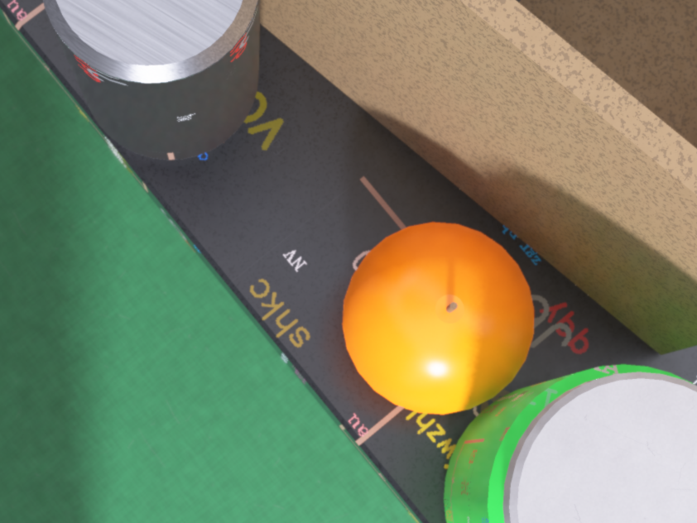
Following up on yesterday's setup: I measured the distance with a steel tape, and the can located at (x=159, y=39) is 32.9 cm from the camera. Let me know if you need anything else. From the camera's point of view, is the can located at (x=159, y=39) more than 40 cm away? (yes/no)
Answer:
no
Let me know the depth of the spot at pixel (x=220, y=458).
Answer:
roughly 98.8 cm
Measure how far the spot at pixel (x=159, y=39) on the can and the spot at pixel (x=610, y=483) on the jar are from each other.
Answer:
roughly 13.7 cm
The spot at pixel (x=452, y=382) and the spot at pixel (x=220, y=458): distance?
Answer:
roughly 63.2 cm
